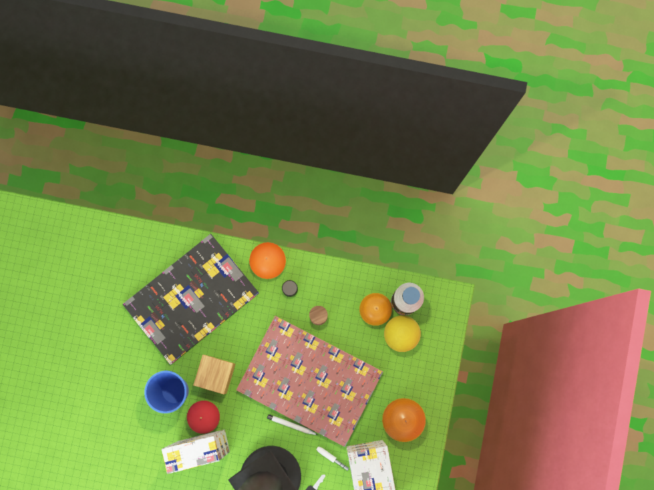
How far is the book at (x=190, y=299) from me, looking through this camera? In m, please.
1.89 meters

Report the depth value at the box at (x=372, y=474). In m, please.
1.72 meters

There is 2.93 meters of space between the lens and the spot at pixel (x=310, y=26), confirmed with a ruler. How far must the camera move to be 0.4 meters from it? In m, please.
2.53 meters

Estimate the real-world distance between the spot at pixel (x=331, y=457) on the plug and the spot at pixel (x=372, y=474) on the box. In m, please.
0.16 meters

